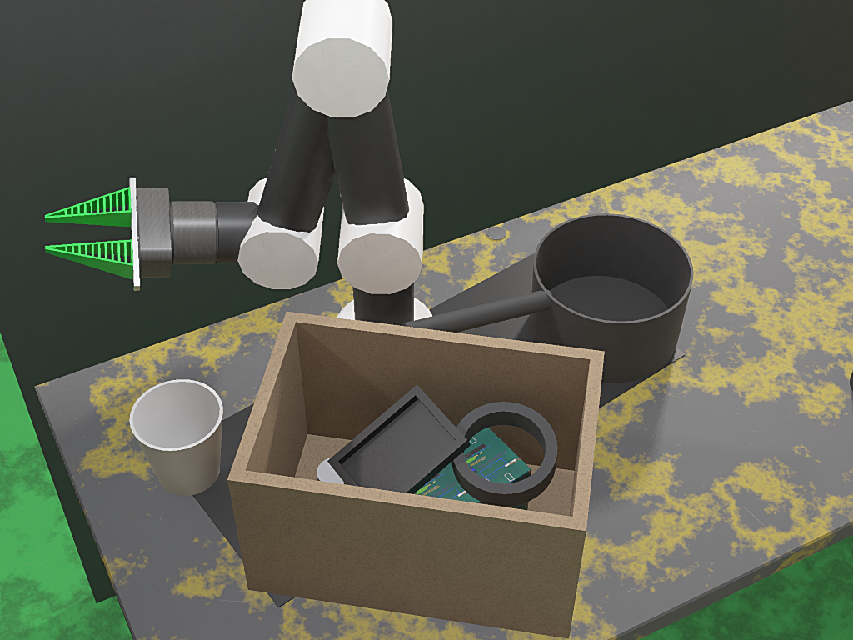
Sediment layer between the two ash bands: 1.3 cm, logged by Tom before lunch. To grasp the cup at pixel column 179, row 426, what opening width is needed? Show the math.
Distance from the camera ~ 120.5 cm
Edges: (134, 435), (220, 439)
Apparent span = sqrt((220 - 134)**2 + (439 - 435)**2) = 86 px
Focal length ~ 1250 px
Real span = distance from the camera * apparent span / focal length = 120.5 * 86 / 1250 = 8.3 cm
